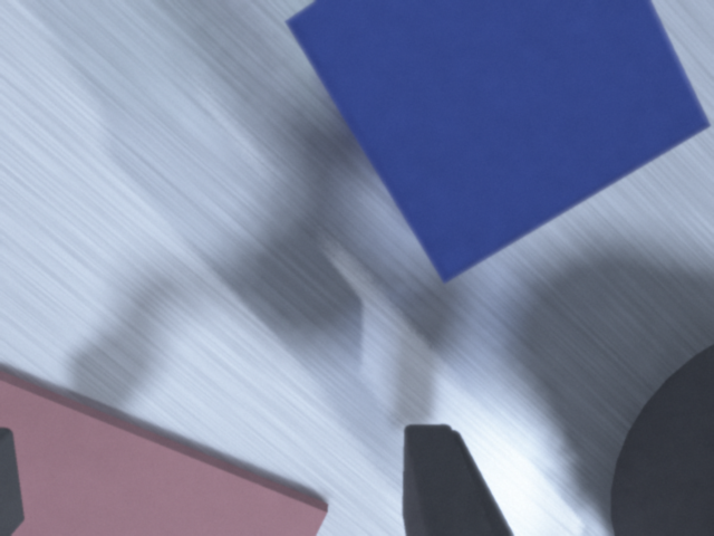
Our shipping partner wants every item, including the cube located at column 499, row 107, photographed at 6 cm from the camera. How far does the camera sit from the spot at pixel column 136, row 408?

Roughly 13 cm.

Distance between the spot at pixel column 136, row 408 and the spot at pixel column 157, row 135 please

Roughly 6 cm.

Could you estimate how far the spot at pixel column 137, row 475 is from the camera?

Roughly 13 cm.

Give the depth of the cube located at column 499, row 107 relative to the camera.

Roughly 7 cm.

